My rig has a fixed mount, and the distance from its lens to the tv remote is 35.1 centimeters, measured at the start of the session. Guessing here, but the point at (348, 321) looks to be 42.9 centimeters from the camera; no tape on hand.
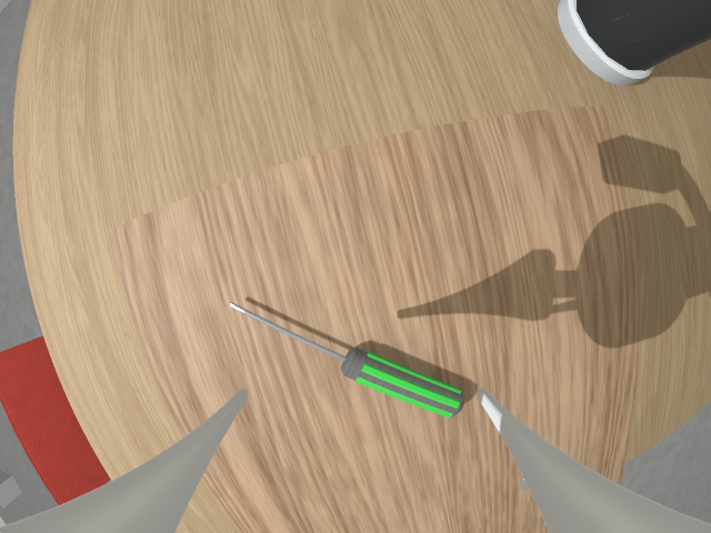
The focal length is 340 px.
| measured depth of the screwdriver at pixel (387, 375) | 18.4 centimeters |
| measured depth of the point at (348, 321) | 20.2 centimeters |
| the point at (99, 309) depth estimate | 21 centimeters |
